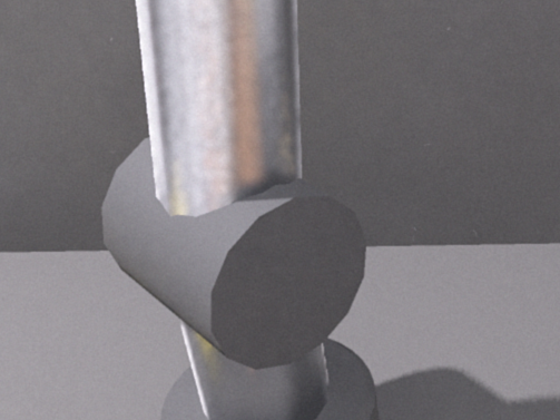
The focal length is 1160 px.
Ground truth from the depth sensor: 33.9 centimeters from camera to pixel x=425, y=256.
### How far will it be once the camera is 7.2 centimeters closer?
Going by the figure you gave, it's 26.7 centimeters.

